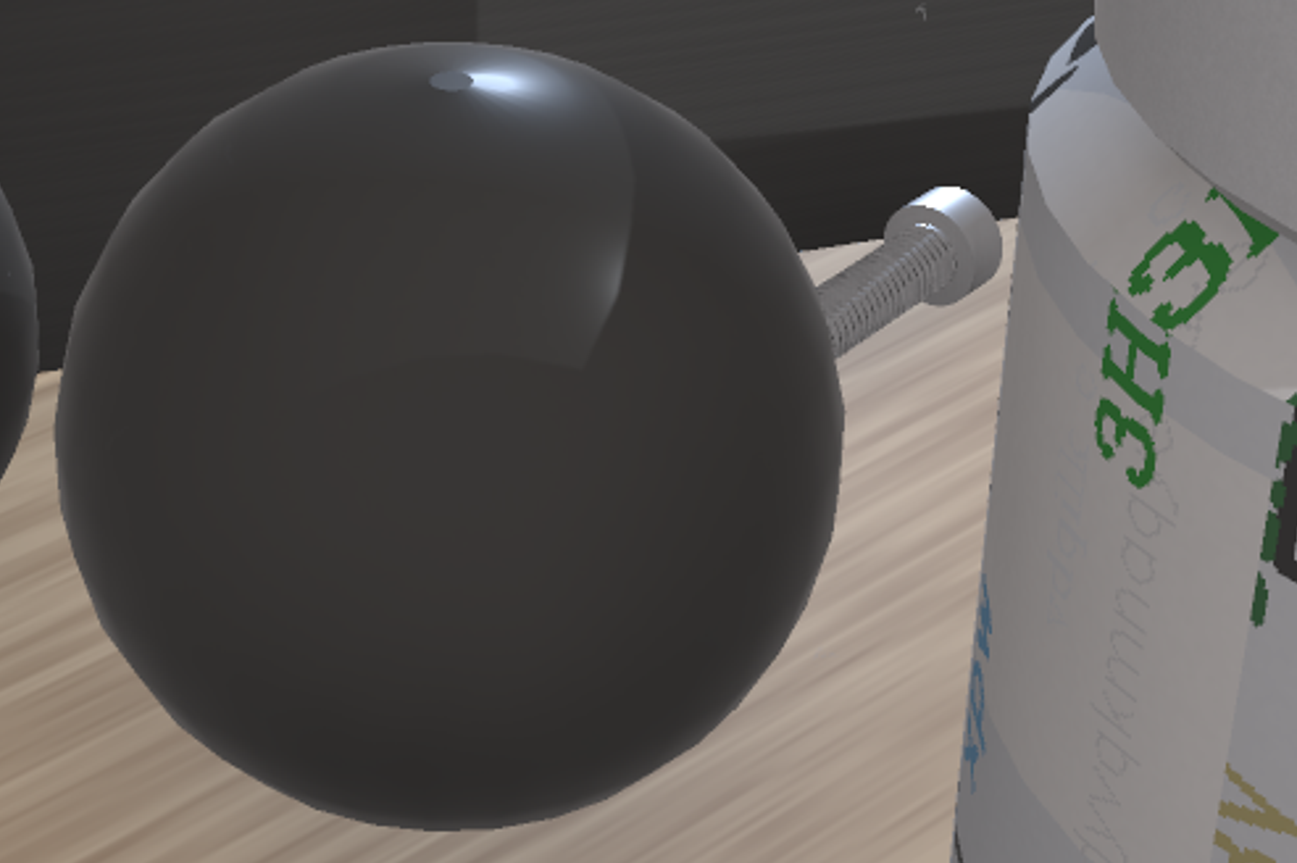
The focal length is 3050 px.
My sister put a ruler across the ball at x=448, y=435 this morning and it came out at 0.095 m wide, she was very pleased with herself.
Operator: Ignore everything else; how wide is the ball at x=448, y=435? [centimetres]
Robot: 9.5 cm
